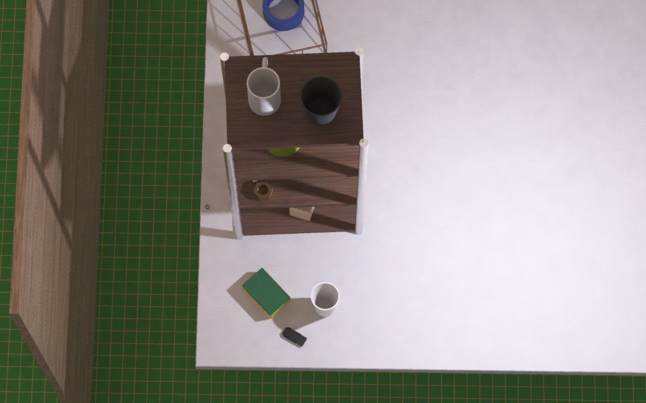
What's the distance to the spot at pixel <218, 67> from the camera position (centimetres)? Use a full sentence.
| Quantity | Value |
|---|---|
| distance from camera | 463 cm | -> The spot at pixel <218, 67> has a depth from the camera of 463 cm.
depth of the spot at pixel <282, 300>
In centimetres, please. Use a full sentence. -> The camera sees the spot at pixel <282, 300> at a depth of 446 cm.
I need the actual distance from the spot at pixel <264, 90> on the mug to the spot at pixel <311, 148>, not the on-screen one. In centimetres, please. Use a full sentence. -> As the crow flies, the spot at pixel <264, 90> on the mug to the spot at pixel <311, 148> is 22 cm.
